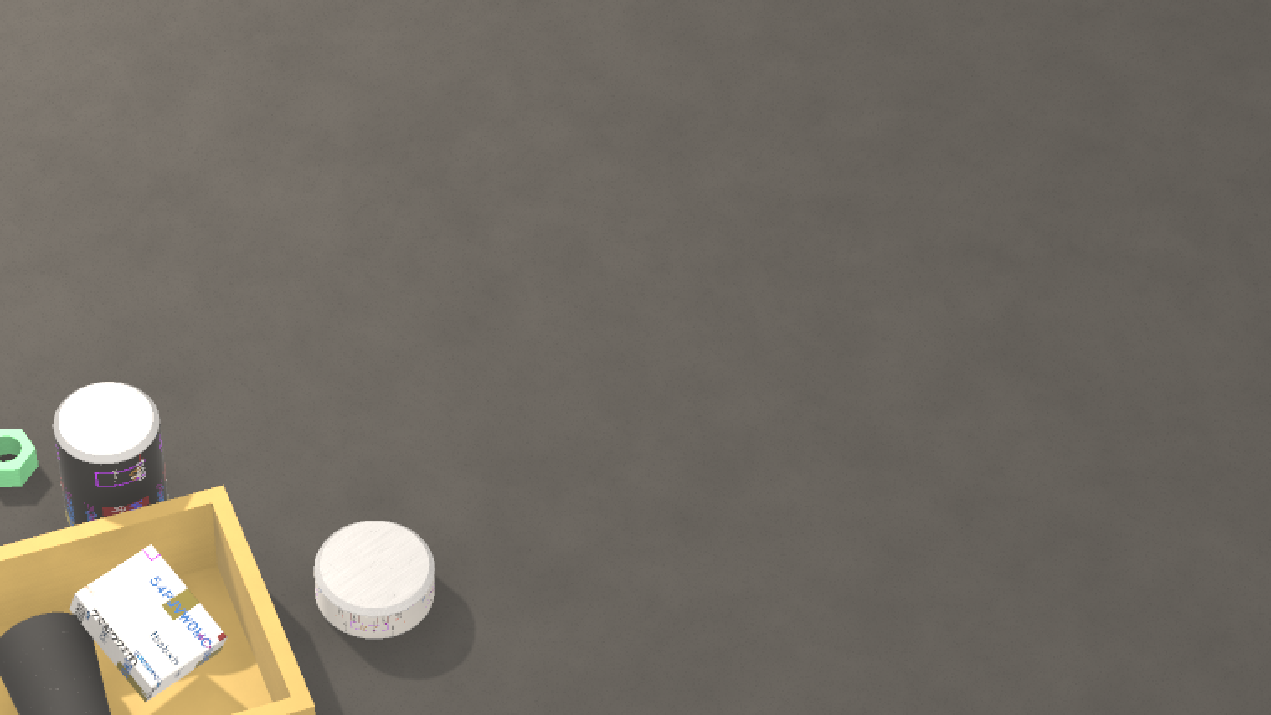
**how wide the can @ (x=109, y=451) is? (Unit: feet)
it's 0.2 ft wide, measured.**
0.2 ft

